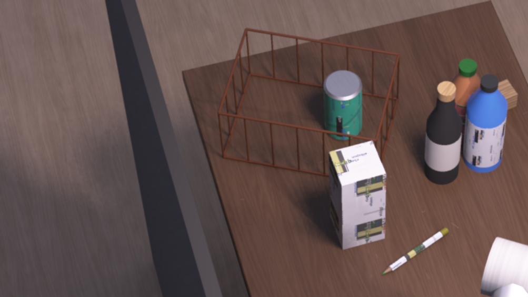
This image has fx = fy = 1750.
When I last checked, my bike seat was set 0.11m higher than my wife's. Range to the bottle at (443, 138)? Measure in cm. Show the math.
Real size ≈ 5.9 cm
Opposite edges: (426, 131), (461, 134)
Apparent size = sqrt((461 - 426)^2 + (134 - 131)^2) = 35 px
Depth = focal length * real size / apparent size = 1750 * 5.9 / 35 = 295.0 cm
